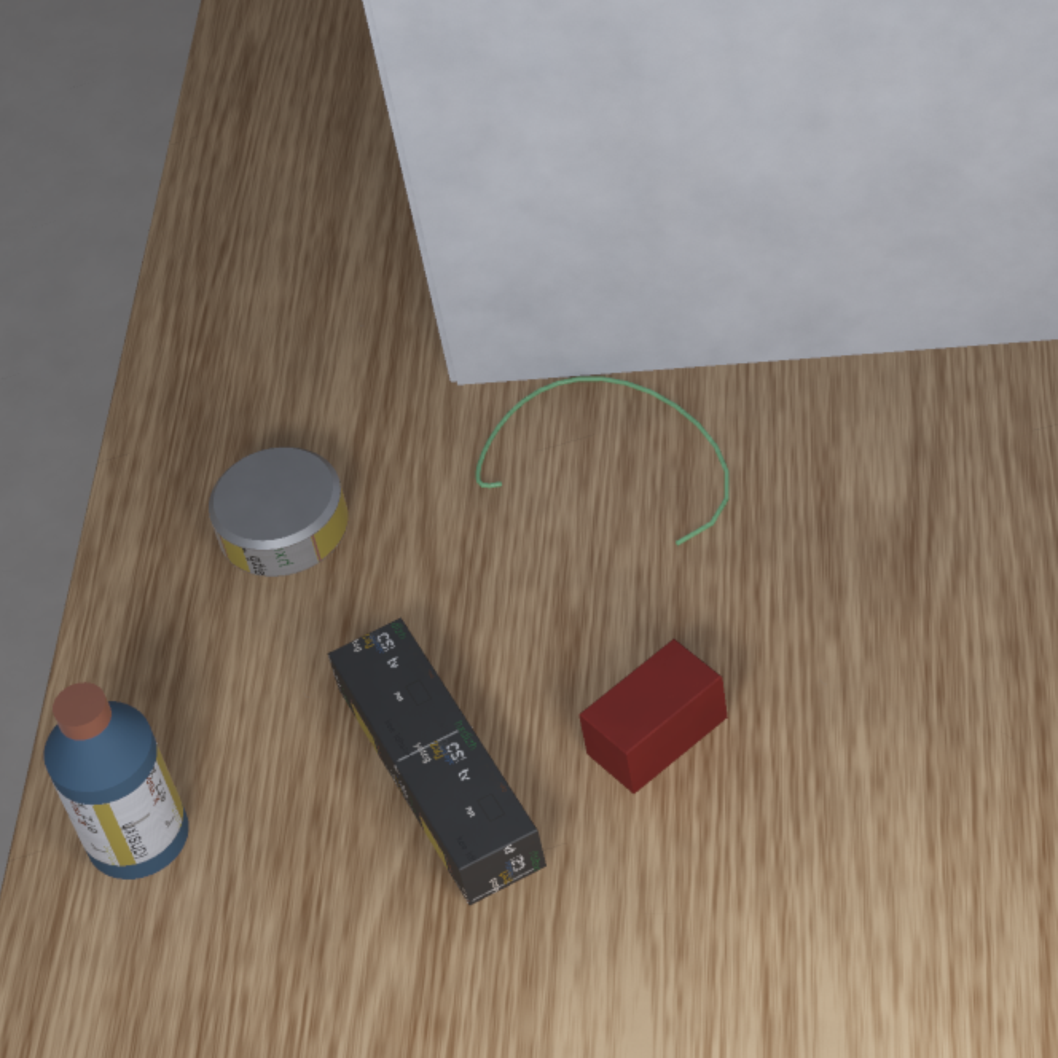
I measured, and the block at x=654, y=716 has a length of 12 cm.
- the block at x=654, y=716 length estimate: 12 cm
